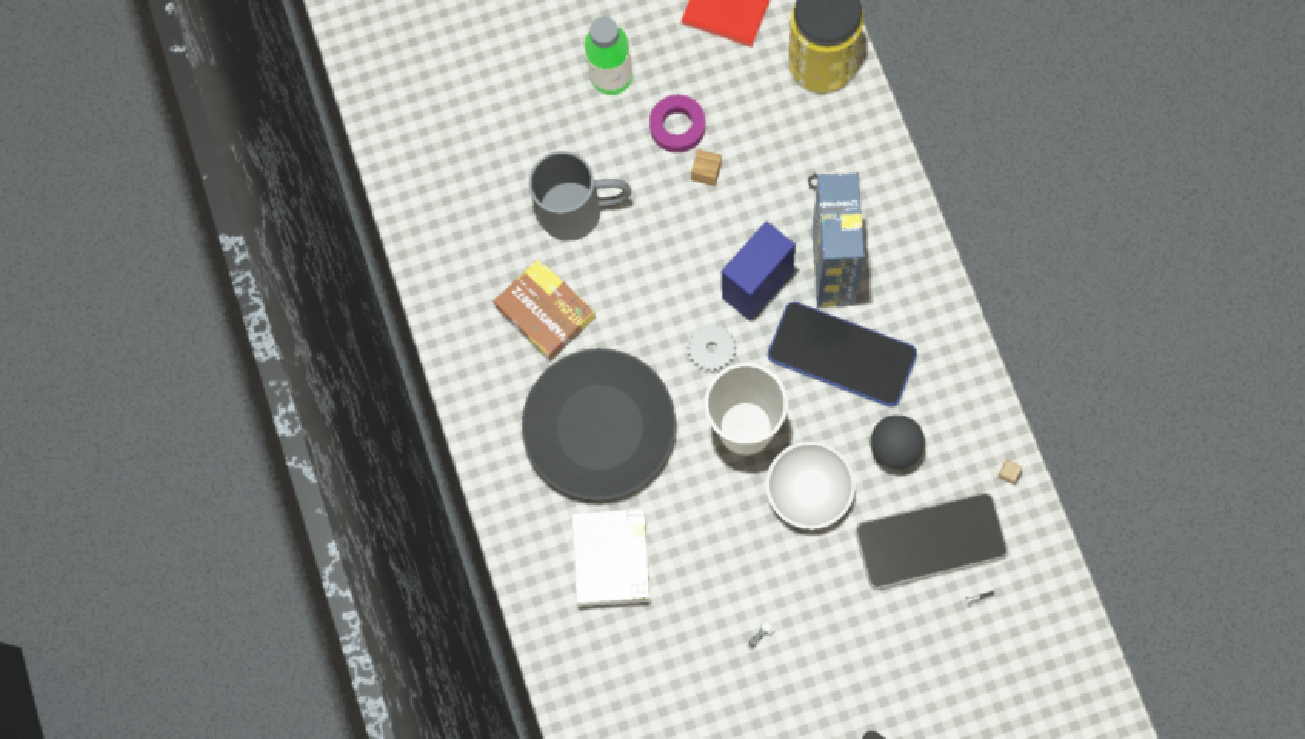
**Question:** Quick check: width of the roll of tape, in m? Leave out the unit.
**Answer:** 0.06

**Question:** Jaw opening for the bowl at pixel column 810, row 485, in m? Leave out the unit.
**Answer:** 0.09

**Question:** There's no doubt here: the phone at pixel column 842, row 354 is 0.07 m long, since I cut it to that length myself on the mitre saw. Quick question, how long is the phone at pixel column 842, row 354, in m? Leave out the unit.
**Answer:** 0.07

